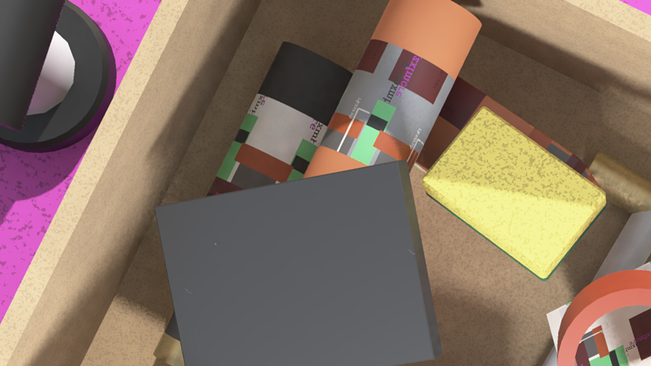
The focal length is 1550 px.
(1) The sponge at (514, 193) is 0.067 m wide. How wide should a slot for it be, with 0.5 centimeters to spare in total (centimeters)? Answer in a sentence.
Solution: Going by the figure you gave, it's 7.2 centimeters.
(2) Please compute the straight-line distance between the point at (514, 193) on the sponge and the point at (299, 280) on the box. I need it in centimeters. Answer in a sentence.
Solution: Measured in 3D, the distance from the point at (514, 193) on the sponge to the point at (299, 280) on the box is 14.5 centimeters.
